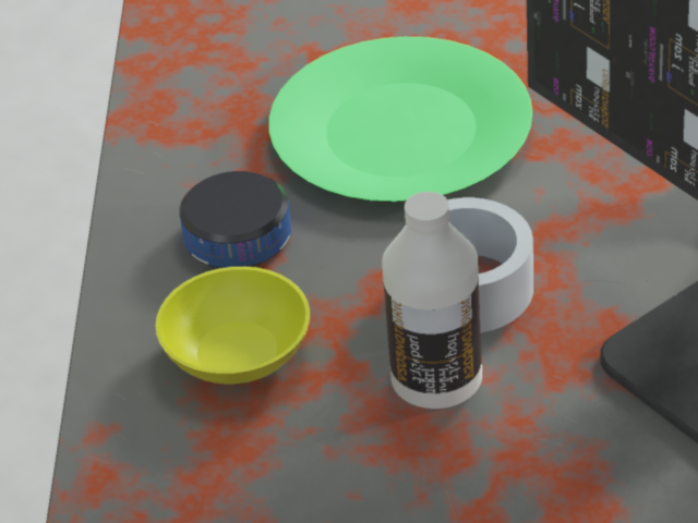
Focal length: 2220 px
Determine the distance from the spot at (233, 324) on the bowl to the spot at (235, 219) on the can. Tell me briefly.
Around 0.09 m, point to point.
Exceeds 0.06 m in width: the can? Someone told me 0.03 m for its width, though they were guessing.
yes
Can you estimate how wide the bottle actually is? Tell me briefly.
About 0.06 m.
